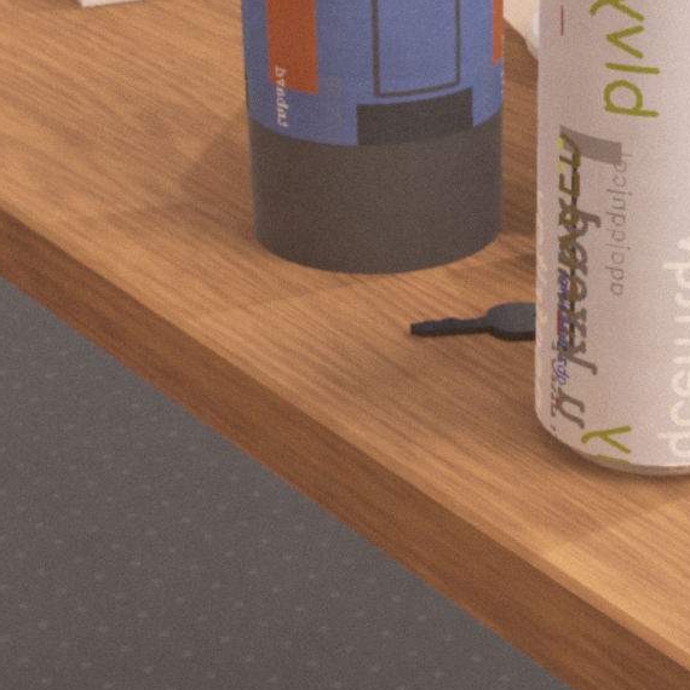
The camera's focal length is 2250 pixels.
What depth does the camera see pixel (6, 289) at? 210.4cm
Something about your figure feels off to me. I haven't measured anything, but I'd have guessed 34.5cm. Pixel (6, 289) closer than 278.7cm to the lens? yes
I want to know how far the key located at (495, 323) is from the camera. 61.2cm
